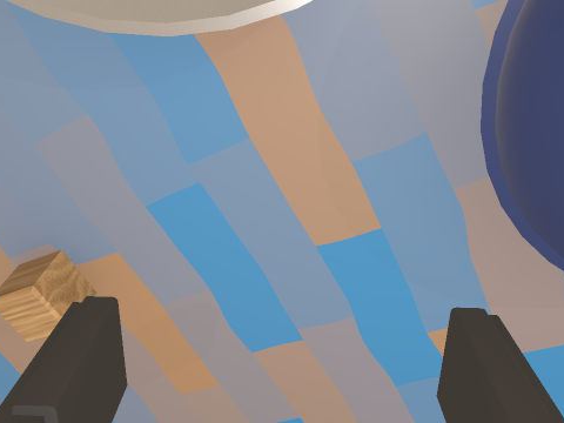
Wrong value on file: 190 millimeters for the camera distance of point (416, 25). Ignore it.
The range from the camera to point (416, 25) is 137 millimeters.
